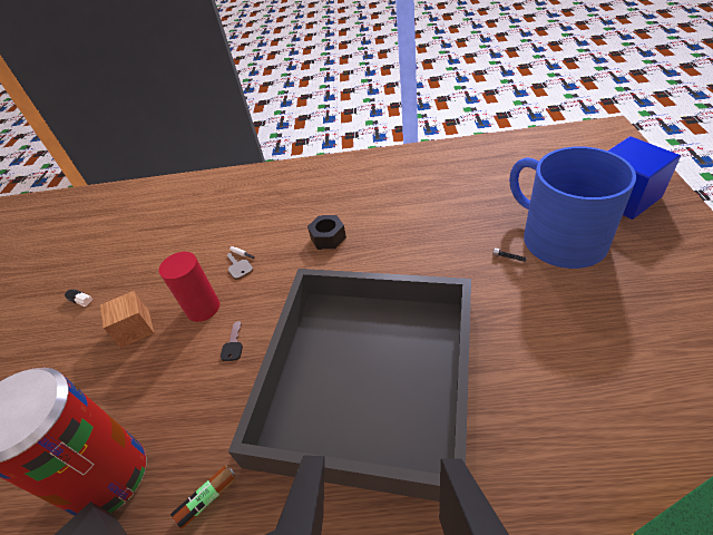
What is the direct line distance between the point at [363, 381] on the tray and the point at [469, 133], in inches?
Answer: About 67.2 inches.
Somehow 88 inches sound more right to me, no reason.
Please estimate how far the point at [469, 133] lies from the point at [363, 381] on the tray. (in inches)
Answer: Looks like 67.2 inches.
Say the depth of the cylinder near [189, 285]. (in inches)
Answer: Roughly 17.5 inches from the viewpoint.
